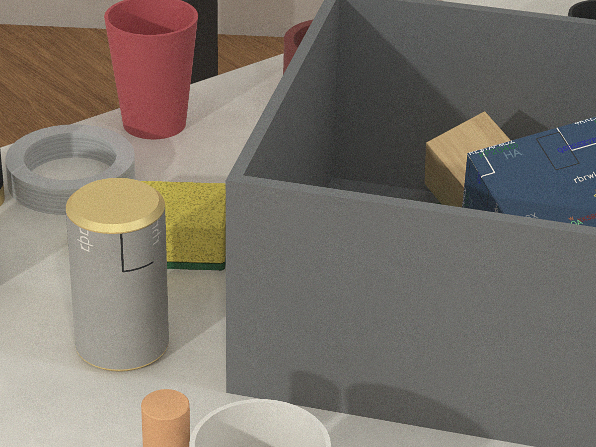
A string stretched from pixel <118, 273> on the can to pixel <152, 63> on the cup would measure 31.7cm.
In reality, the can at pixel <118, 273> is 6.5cm wide.
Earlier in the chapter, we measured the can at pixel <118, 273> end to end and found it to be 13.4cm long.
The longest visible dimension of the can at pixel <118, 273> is 13.4cm.
